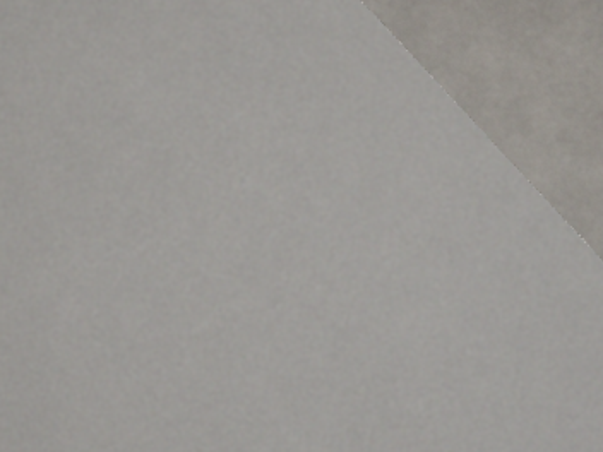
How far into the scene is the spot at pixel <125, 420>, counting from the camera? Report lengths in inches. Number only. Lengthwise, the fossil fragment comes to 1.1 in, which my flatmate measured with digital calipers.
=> 13.2
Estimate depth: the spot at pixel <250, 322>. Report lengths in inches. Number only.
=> 14.2
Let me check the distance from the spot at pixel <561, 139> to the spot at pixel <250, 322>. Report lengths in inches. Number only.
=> 38.5
